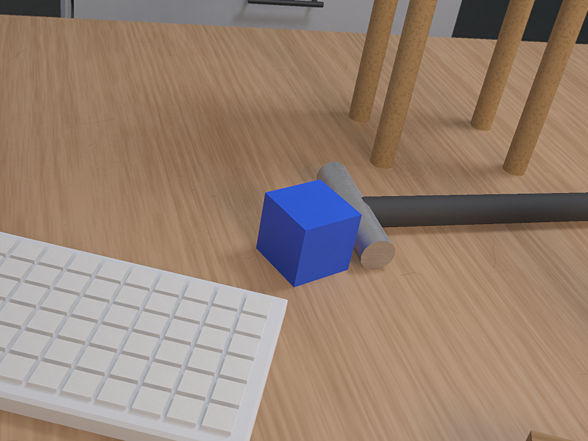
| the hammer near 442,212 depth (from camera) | 60.6 centimeters |
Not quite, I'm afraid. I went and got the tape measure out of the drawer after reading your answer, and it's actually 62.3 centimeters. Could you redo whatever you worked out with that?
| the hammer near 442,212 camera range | 62.3 centimeters |
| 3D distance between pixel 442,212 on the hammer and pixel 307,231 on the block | 15.5 centimeters |
